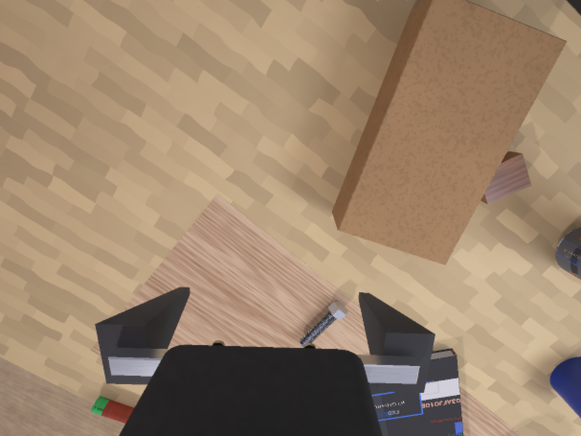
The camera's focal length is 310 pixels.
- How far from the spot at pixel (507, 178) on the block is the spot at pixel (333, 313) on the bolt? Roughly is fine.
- 22 cm
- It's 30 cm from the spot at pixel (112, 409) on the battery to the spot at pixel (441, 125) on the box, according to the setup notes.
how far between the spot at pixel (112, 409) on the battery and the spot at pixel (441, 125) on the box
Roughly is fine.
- 30 cm
